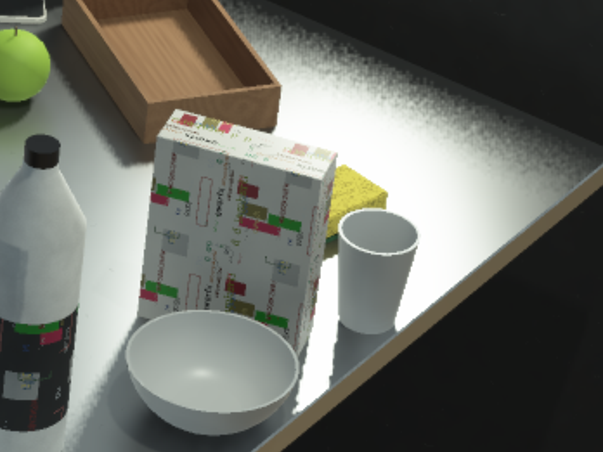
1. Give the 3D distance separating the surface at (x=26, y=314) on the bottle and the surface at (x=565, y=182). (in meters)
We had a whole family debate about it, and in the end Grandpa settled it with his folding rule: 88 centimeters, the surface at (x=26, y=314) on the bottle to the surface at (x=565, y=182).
0.88 m
